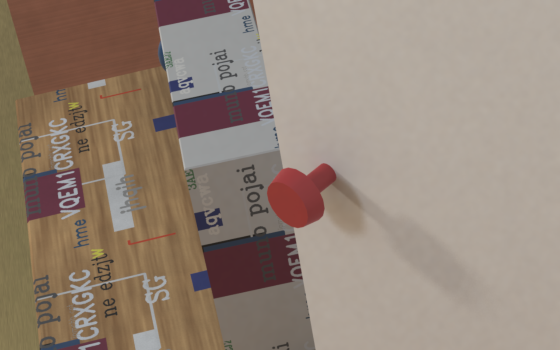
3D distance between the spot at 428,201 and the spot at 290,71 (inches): 3.3
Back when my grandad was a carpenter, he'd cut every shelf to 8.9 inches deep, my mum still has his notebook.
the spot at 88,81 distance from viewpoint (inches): 61
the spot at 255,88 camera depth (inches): 33.7
